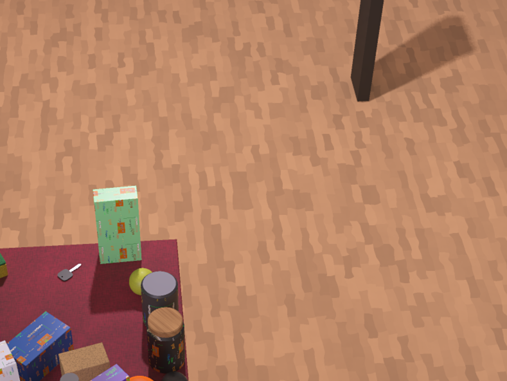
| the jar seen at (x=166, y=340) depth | 2.01 m |
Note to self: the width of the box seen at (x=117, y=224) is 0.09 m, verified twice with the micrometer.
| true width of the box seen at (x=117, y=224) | 0.09 m |
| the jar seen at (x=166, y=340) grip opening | 0.07 m |
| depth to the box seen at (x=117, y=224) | 2.25 m |
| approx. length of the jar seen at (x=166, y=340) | 0.14 m |
